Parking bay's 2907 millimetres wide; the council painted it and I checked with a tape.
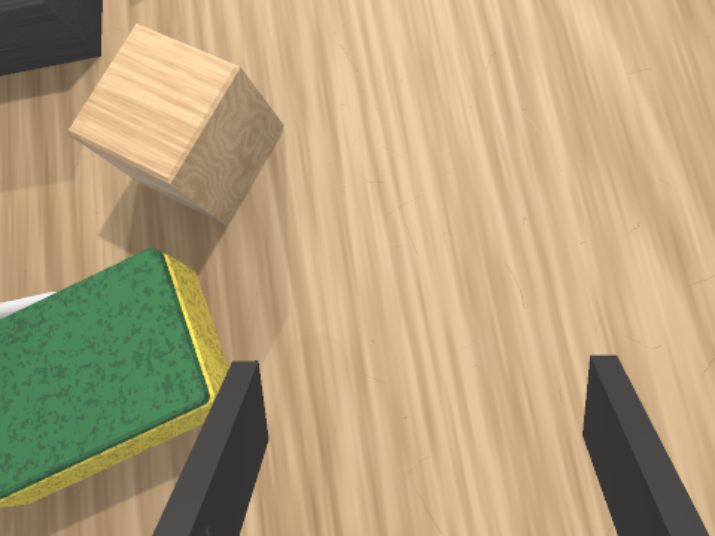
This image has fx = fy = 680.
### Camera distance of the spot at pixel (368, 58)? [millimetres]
266 millimetres.

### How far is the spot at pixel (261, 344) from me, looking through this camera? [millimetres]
246 millimetres.

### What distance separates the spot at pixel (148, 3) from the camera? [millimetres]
298 millimetres.

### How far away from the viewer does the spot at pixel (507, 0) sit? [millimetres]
258 millimetres.

